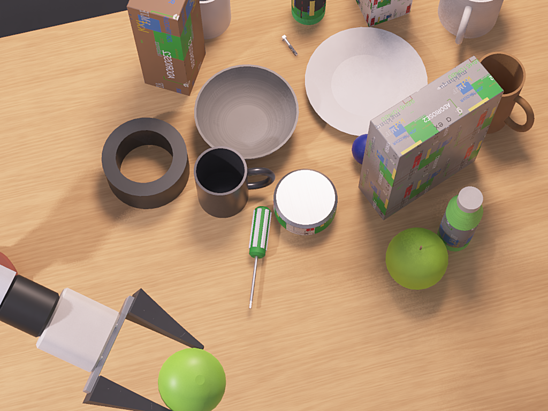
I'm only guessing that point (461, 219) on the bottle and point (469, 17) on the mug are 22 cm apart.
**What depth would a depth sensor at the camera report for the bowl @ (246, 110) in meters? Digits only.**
1.55

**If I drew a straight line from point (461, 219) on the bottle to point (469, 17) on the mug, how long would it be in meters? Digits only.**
0.3

